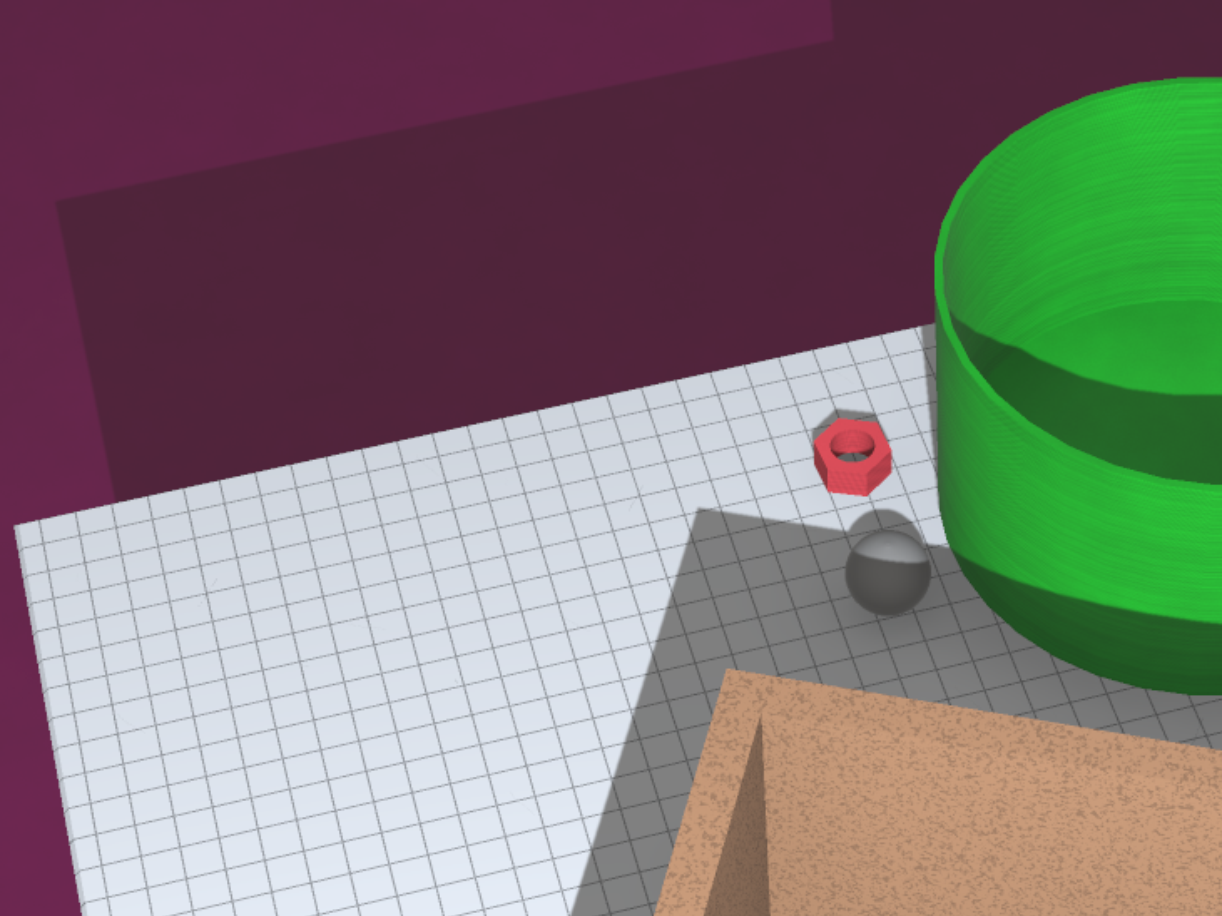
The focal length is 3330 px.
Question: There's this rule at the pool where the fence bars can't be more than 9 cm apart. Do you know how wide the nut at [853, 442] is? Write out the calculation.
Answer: Distance from the camera: about 124.4 cm
Edges: (814, 457), (890, 457)
Size in pixels = 890 - 814 = 76 px
True size = distance from the camera * size in pixels / focal length = 124.4 * 76 / 3330 = 2.8 cm
